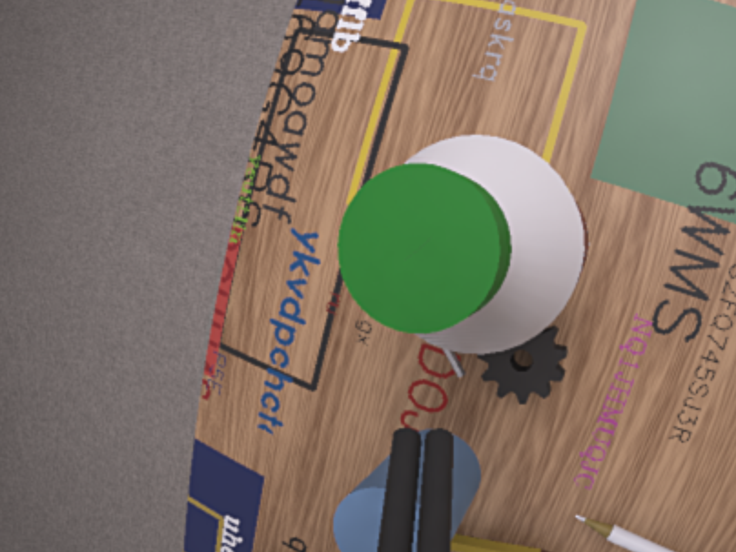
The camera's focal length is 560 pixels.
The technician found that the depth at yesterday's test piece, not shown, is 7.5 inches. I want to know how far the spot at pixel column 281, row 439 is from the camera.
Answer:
11.3 inches.
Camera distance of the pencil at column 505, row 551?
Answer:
9.2 inches.
